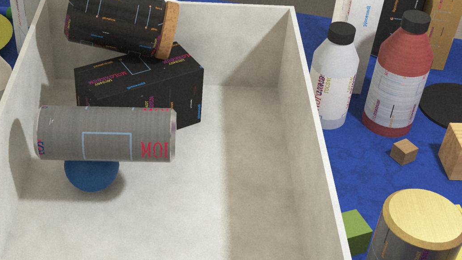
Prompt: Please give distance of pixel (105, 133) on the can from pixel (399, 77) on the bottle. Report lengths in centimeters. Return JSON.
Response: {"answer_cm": 34.2}

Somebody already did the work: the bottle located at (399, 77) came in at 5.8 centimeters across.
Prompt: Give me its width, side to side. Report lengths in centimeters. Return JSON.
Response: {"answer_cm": 5.8}

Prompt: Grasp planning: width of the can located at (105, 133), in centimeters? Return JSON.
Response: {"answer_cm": 5.1}

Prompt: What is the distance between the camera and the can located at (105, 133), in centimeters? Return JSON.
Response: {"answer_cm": 60.6}

